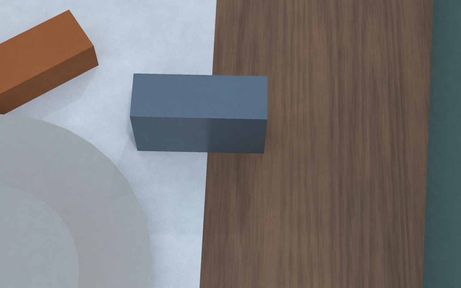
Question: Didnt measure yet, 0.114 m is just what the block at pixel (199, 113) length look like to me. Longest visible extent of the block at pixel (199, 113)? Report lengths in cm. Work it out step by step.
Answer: Distance ≈ 50.5 cm
Endpoints: (130, 111), (267, 115)
Size in pixels = sqrt((267 - 130)^2 + (115 - 111)^2) = 137 px
Focal length ≈ 800 px
Actual size = distance * size in pixels / focal length = 50.5 * 137 / 800 = 8.6 cm
